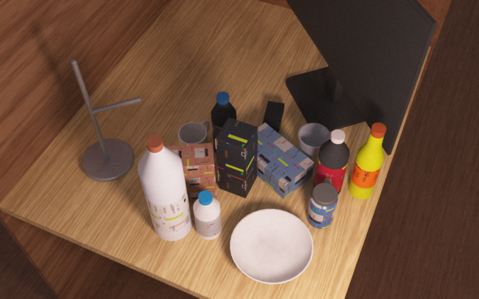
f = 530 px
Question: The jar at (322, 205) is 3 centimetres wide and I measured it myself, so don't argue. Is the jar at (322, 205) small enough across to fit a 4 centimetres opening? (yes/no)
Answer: yes

